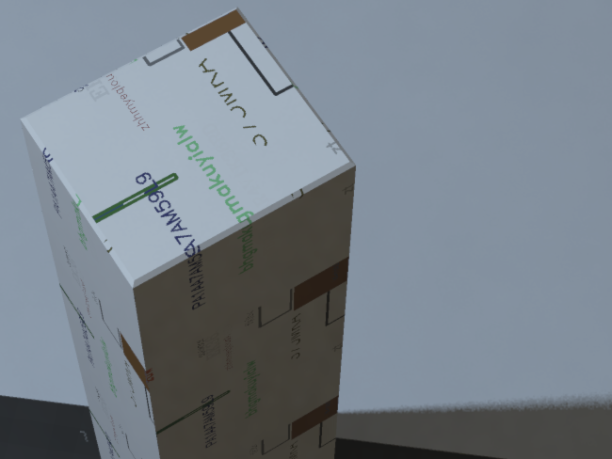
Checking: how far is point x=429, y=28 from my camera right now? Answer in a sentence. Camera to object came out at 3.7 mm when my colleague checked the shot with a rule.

I think there's been a mix-up: it looks like 564 mm, not 3.7 mm.

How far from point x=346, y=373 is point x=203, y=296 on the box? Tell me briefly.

Estimated: 190 mm.

